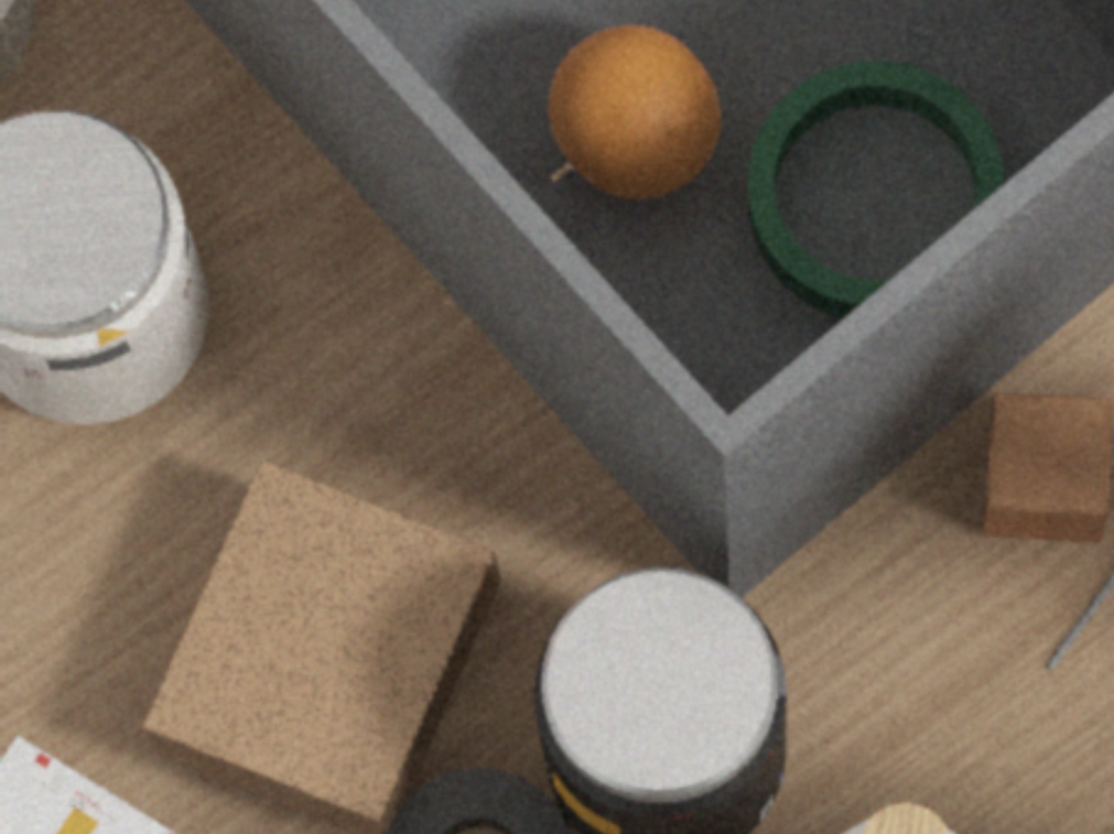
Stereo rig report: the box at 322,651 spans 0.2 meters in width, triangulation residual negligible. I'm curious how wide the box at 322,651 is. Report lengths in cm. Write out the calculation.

Actual span ≈ 20.0 cm, as given
Answer: 20.0 cm
